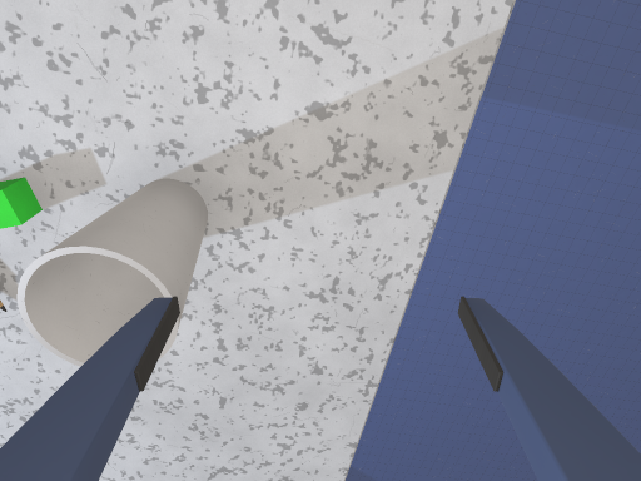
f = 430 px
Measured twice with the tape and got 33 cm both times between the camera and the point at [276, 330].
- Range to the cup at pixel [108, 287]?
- 23.4 cm
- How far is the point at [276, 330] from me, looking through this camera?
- 33 cm
